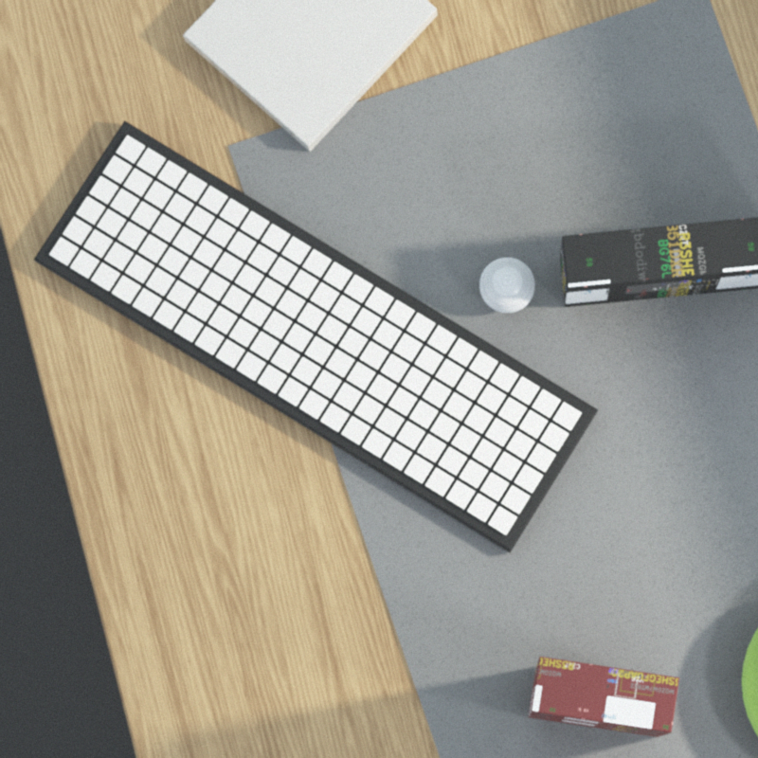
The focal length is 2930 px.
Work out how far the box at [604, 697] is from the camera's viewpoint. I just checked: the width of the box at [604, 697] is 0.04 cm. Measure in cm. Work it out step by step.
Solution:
0.04 cm can't be right, so I'll go by the picture.
True span ≈ 4.3 cm
Edge pixels: (599, 728), (608, 667)
Apparent span = √((608 - 599)² + (728 - 667)²) = 62 px
Depth = focal length × true span / apparent span = 2930 × 4.3 / 62 = 203.2 cm
